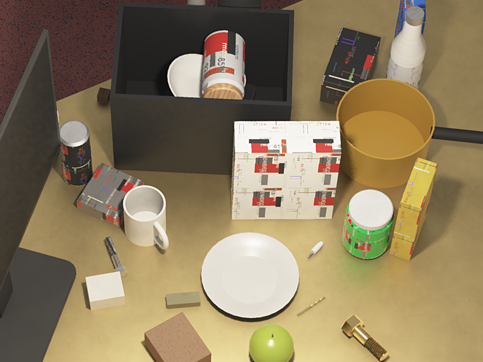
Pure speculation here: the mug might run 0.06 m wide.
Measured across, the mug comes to 0.07 m.
